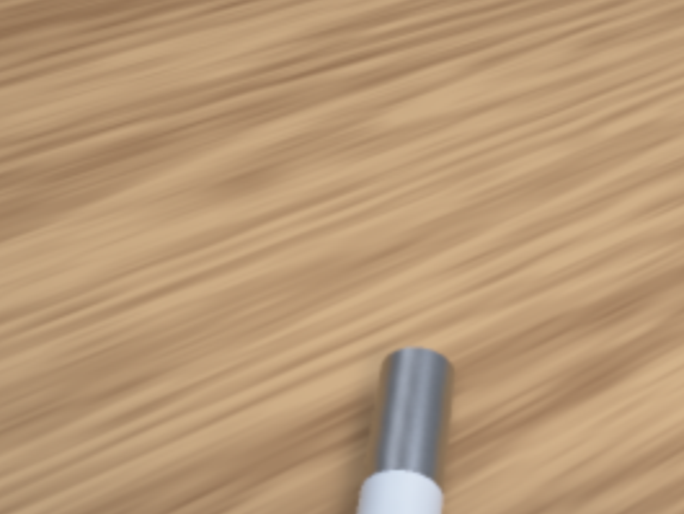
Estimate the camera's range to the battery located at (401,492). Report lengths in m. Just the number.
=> 0.216
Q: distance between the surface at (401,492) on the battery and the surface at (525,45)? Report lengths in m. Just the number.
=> 0.159
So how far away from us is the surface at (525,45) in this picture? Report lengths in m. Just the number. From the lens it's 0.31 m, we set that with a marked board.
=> 0.31
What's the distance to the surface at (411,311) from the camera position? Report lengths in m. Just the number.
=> 0.244
